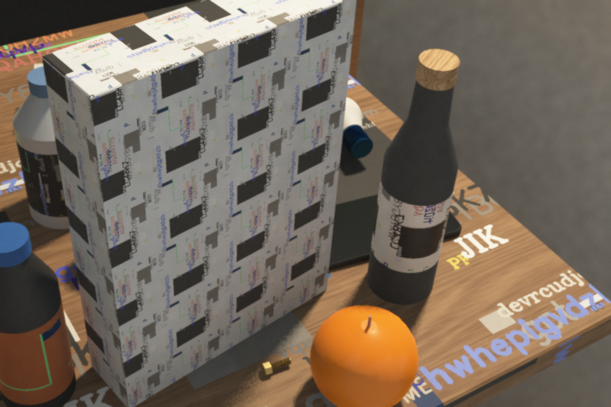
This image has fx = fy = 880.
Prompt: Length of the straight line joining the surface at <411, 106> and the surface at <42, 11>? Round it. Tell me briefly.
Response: Around 66 cm.

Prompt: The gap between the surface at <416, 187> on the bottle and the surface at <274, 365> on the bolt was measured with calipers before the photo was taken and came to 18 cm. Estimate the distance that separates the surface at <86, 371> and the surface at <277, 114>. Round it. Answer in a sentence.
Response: It comes to 26 cm.

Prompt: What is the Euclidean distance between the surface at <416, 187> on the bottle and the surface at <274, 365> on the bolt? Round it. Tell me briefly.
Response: Using the given value, 18 cm.

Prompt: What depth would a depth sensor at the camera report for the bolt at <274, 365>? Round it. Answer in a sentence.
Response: The camera is 70 cm from the bolt at <274, 365>.

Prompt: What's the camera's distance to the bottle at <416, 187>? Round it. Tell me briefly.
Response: Depth: 68 cm.

